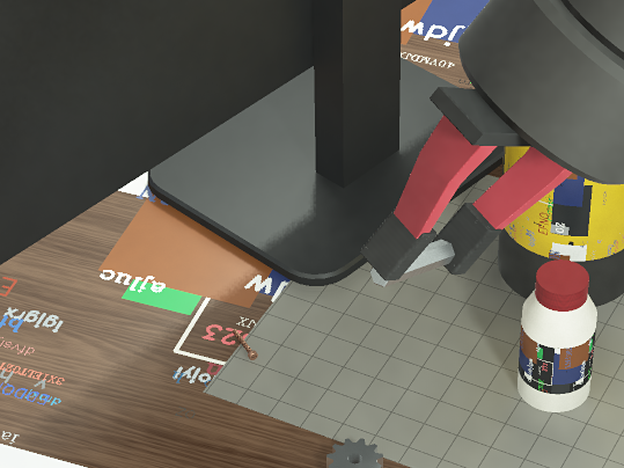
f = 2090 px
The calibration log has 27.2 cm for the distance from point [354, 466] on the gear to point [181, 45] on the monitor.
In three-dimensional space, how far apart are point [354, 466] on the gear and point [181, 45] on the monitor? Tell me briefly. 27.2 cm
